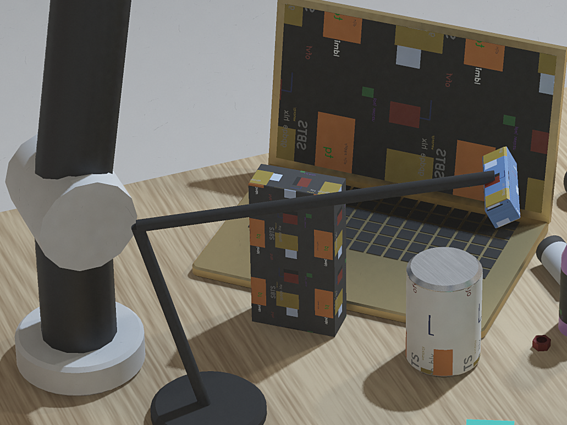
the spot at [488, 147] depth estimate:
3.1 metres
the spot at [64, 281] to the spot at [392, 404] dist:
0.3 metres
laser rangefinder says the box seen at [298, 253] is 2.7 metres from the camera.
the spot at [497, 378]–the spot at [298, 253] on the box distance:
0.2 metres
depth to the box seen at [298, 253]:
2.7 metres
